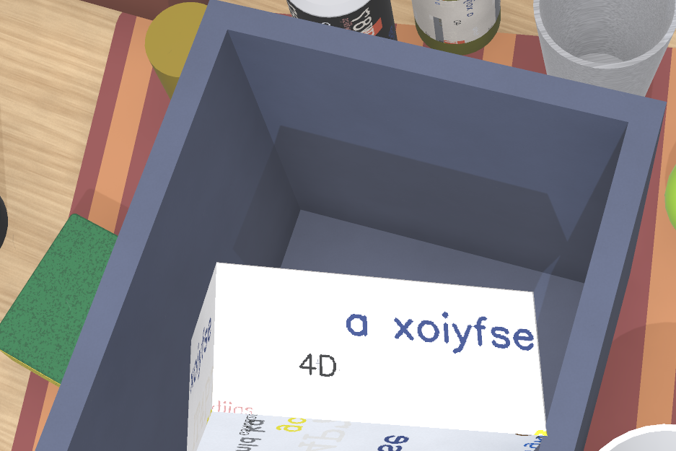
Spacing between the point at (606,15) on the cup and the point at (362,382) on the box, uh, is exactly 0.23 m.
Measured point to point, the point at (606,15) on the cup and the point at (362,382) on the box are 0.23 m apart.
